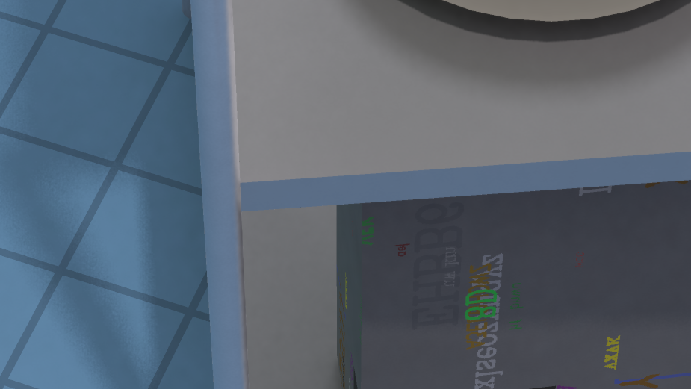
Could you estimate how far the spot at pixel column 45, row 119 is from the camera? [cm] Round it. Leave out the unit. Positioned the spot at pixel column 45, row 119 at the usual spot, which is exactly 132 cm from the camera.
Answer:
132
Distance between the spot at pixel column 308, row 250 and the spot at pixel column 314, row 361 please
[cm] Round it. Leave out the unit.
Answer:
5
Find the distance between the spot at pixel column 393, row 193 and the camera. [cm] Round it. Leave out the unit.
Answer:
99
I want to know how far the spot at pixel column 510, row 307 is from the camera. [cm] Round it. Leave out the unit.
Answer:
111
